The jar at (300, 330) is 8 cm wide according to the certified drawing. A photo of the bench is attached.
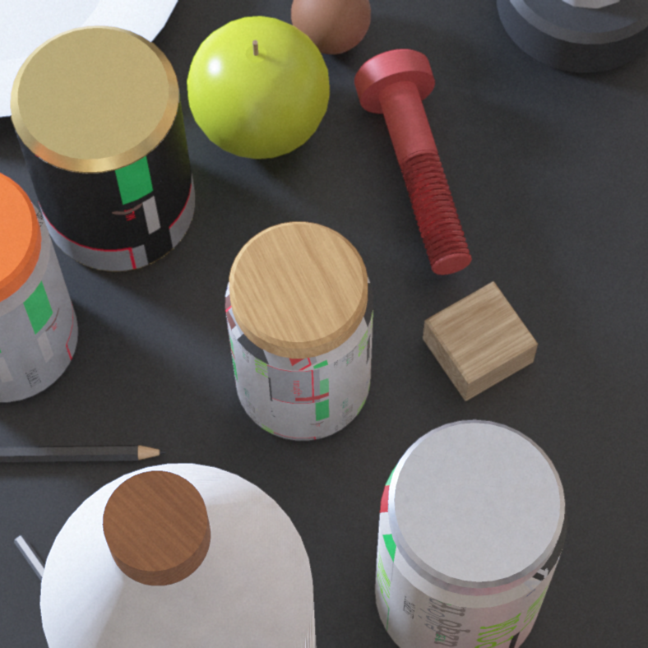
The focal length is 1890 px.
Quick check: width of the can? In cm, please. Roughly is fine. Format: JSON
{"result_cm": 9}

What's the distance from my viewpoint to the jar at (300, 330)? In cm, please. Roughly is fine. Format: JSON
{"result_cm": 103}

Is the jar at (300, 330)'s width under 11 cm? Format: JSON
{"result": true}

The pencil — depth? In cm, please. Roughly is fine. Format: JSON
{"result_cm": 115}

